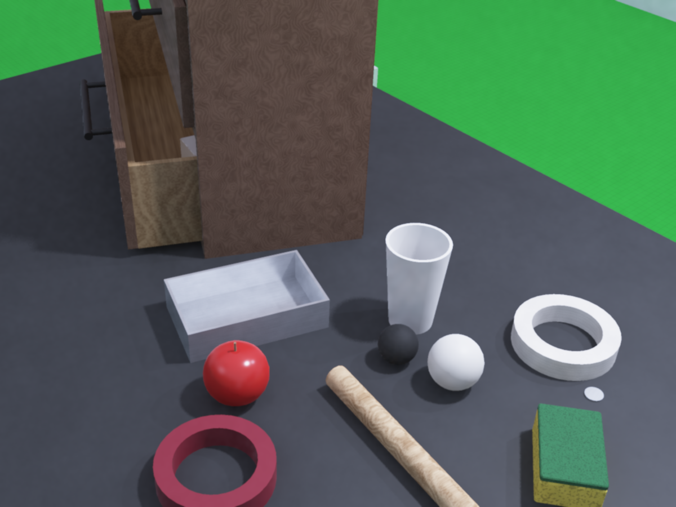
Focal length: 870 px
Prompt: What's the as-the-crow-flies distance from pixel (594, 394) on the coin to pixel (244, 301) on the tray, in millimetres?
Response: 391 mm

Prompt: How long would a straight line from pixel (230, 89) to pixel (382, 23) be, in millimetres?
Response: 3304 mm

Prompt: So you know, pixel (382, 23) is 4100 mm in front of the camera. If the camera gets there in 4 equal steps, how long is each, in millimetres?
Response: 1025 mm

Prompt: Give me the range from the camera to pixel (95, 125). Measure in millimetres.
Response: 1316 mm

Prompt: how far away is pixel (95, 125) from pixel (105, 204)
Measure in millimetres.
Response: 224 mm

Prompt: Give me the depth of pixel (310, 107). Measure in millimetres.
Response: 973 mm

